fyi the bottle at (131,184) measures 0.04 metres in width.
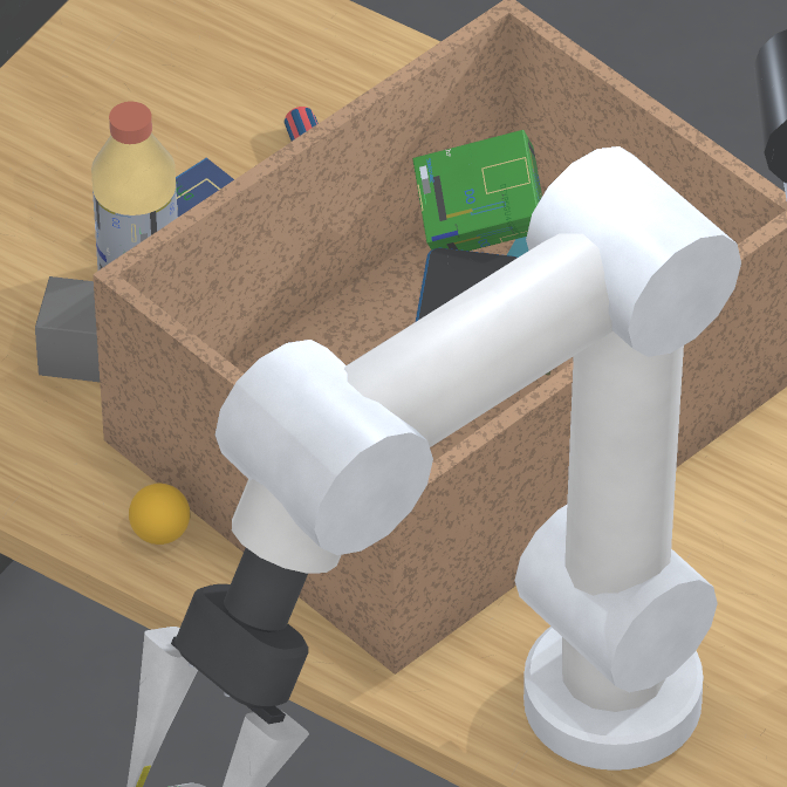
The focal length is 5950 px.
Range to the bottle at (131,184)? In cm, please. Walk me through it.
Physical size = 4.0 cm (as stated)
Edges: (93, 187), (175, 182)
Size in the image = sqrt((175 - 93)**2 + (187 - 182)**2) = 82 px
Distance = focal length * physical size / size in the image = 5950 * 4.0 / 82 = 290.2 cm
